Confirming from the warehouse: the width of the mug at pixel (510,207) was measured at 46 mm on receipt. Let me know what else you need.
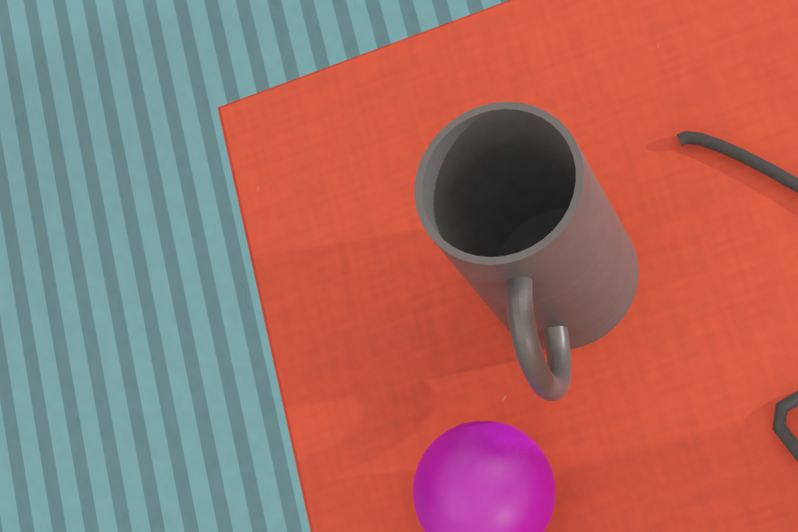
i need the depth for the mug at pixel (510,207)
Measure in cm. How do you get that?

Physical size ~ 4.6 cm (your figure)
Opposite edges: (469, 284), (604, 193)
Size in pixels = sqrt((604 - 469)**2 + (284 - 193)**2) = 163 px
Focal length ~ 1900 px
Depth = focal length * physical size / size in pixels = 1900 * 4.6 / 163 = 53.6 cm
